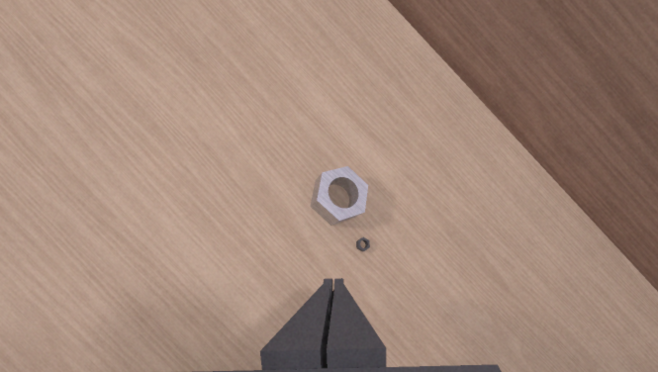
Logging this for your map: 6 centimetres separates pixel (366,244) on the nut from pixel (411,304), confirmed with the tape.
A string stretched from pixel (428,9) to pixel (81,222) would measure 52.9 centimetres.
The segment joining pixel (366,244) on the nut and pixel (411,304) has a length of 6 centimetres.
